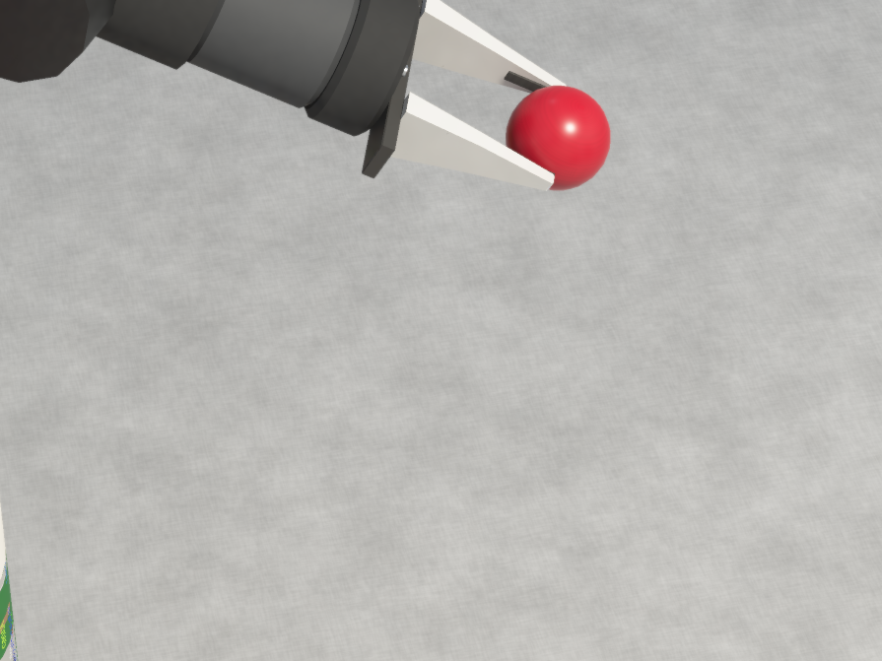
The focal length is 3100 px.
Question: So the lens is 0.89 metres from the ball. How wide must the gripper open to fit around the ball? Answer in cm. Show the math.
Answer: Distance from the camera = 89.0 cm (your figure)
Endpoints: (525, 97), (597, 170)
Size in the image = √((597 − 525)² + (170 − 97)²) = 103 px
Actual size = distance from the camera × size in the image ÷ focal length = 89.0 × 103 ÷ 3100 = 3.0 cm
